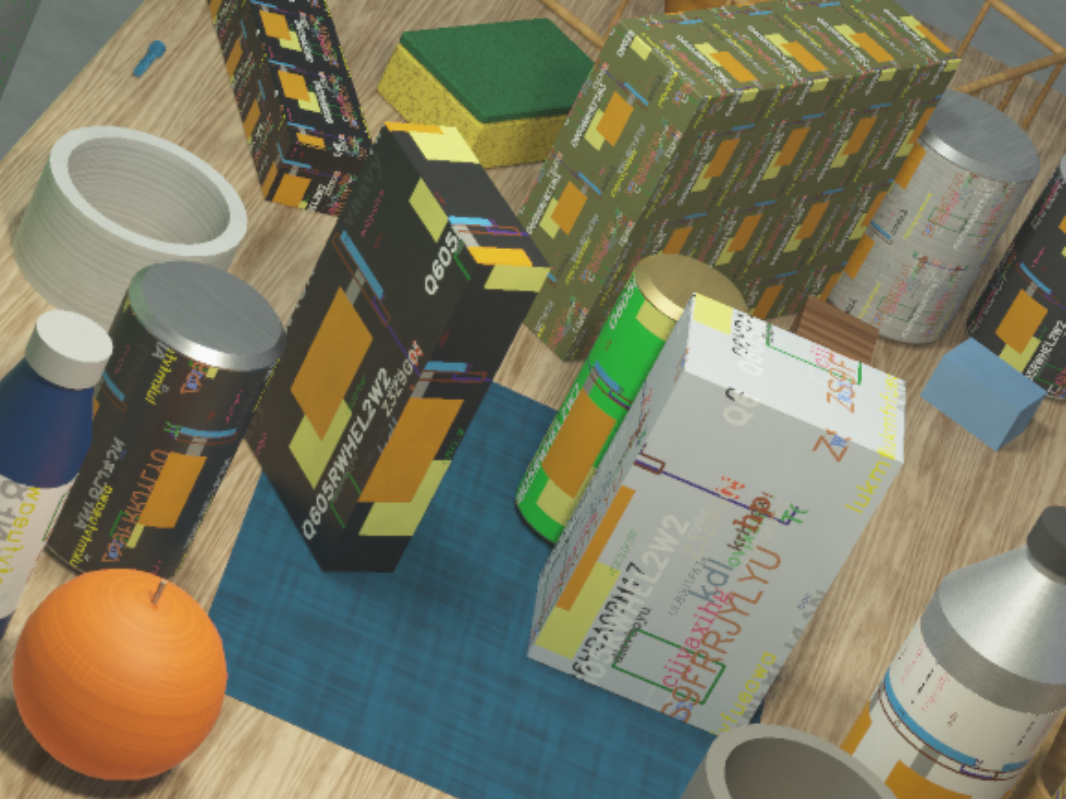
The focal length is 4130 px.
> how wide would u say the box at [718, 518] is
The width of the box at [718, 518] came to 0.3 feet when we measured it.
0.3 feet
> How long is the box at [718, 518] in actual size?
0.5 feet
